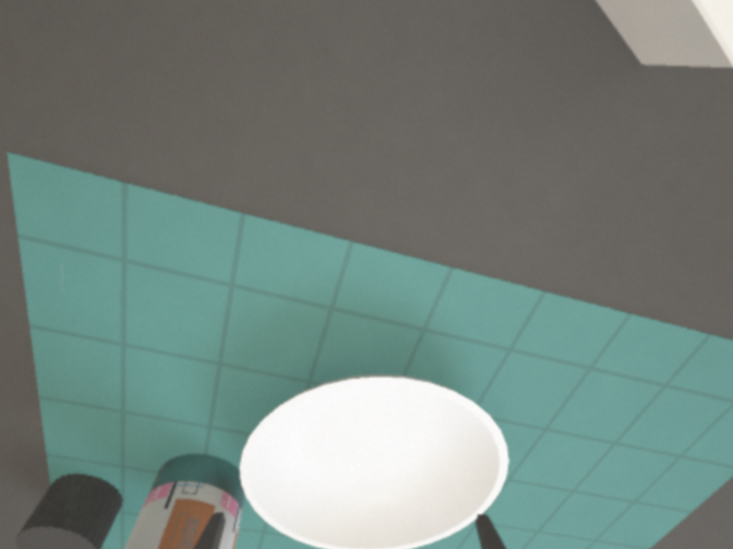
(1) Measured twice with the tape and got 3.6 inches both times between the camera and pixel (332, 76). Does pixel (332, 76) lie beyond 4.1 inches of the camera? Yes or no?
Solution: no
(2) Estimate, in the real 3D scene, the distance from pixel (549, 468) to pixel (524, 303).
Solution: 2.9 inches
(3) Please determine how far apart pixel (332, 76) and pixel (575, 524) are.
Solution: 7.3 inches
